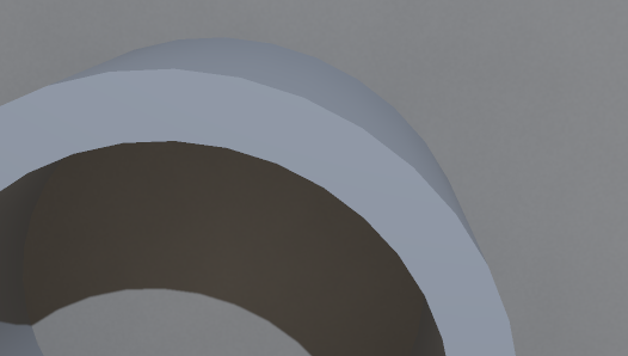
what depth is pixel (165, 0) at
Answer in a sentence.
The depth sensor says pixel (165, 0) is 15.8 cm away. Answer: The distance from the camera to pixel (165, 0) is 15.8 cm.
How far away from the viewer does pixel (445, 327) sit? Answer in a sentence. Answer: Relative to the camera, pixel (445, 327) sits at a depth of 11.9 cm.
